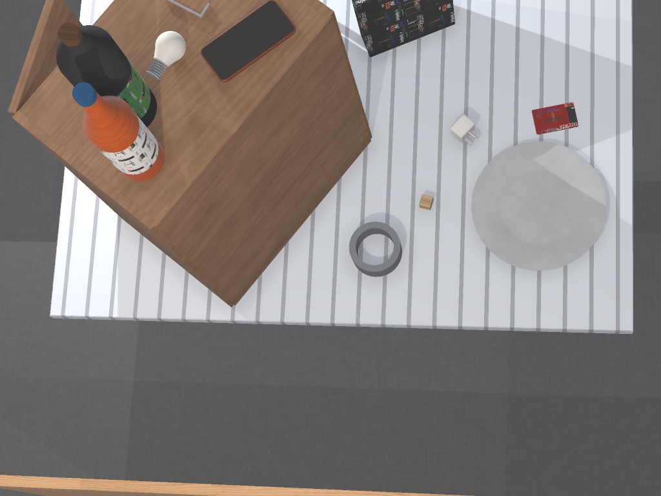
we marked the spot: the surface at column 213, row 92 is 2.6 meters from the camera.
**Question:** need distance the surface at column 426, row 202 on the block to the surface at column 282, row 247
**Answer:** 0.38 meters

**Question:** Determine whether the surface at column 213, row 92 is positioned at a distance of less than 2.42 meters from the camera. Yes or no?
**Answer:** no

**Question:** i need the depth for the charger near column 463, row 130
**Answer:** 3.29 meters

